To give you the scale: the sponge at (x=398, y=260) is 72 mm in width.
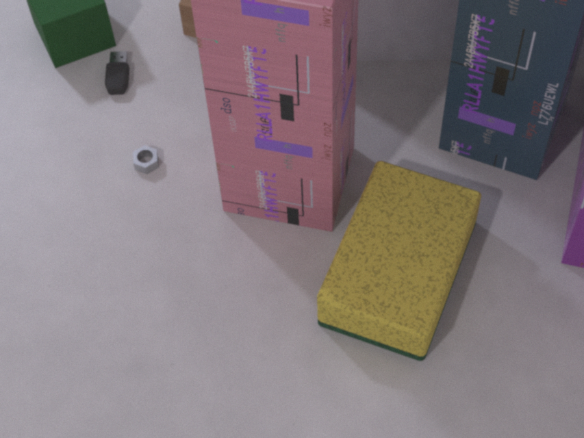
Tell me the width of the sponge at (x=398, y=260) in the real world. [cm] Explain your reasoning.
Real size = 7.2 cm (given)
Answer: 7.2 cm
